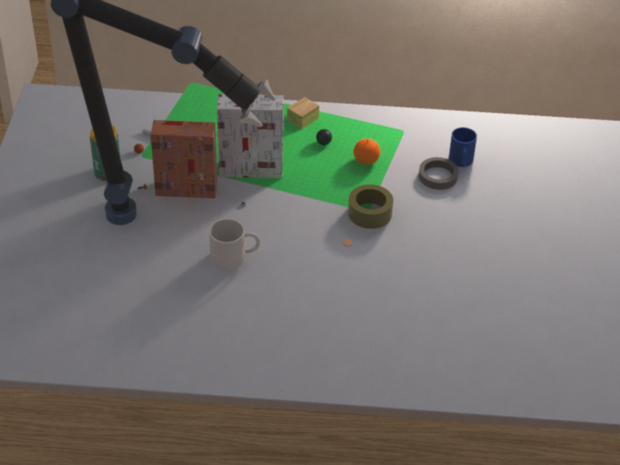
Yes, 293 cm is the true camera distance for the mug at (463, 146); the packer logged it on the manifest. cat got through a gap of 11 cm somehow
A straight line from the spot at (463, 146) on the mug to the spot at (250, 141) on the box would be 49 cm long.
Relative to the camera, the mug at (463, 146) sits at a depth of 293 cm.
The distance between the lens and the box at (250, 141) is 285 cm.
